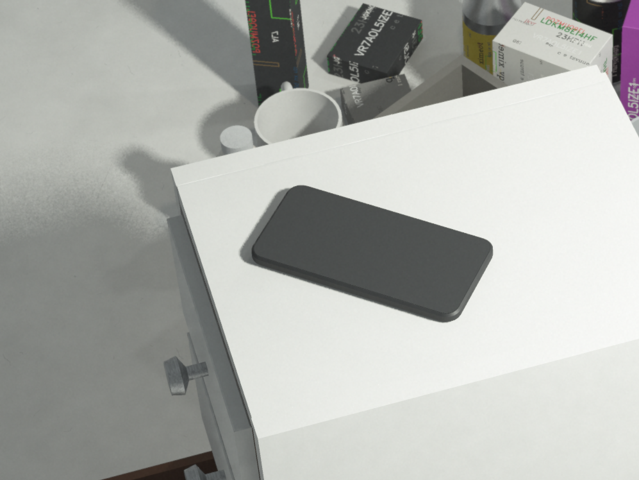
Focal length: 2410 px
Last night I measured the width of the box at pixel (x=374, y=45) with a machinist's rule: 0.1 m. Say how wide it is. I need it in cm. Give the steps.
True size ≈ 10.0 cm (given)
There's nothing to calculate: the width is 10.0 cm.
